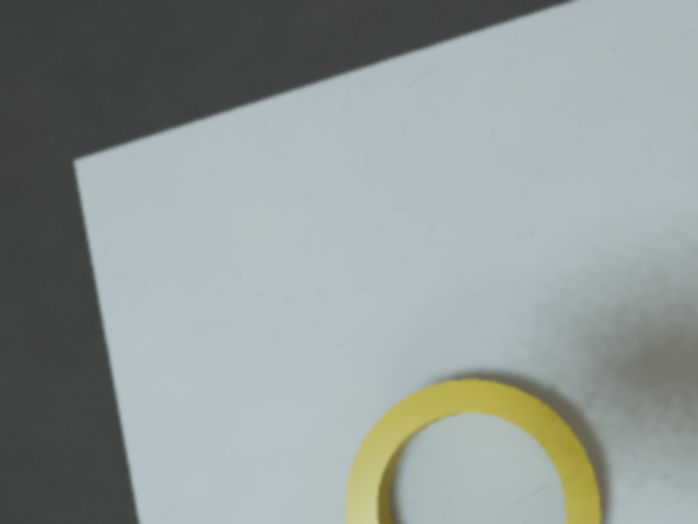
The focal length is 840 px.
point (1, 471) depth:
122.8 centimetres.
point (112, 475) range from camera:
118.3 centimetres.
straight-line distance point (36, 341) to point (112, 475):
22.8 centimetres.
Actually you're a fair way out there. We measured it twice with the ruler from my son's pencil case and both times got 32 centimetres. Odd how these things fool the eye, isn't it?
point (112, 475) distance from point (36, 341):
32 centimetres.
